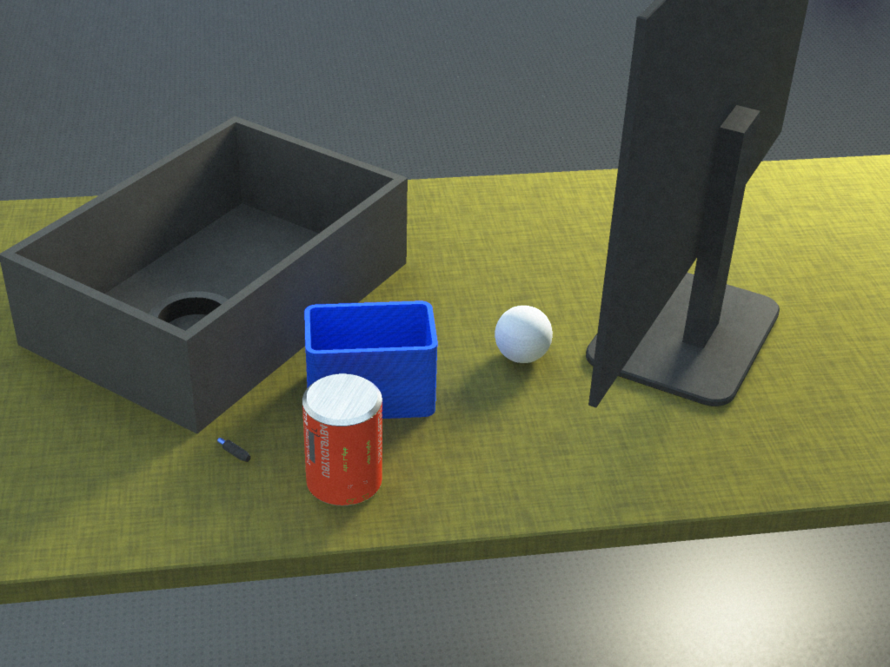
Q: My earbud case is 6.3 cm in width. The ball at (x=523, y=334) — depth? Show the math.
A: Actual size ≈ 6.2 cm
Edge pixels: (494, 334), (552, 334)
Size in pixels = 552 - 494 = 58 px
Focal length ≈ 1300 px
Distance = focal length × actual size / size in pixels = 1300 × 6.2 / 58 = 139.0 cm
